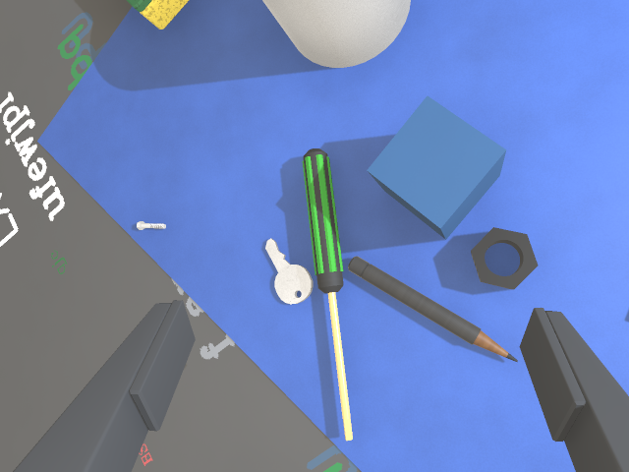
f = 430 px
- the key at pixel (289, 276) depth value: 24 centimeters
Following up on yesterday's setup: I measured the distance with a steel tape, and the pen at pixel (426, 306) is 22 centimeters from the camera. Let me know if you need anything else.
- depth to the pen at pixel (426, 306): 22 centimeters
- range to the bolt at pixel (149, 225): 29 centimeters
